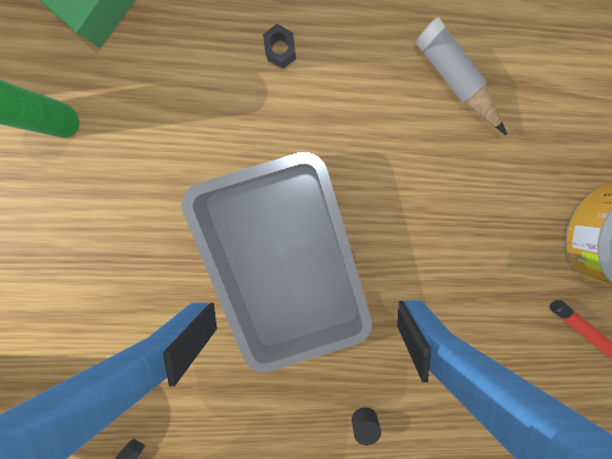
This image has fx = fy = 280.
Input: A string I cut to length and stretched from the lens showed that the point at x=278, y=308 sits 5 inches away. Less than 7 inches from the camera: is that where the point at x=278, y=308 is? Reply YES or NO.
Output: YES
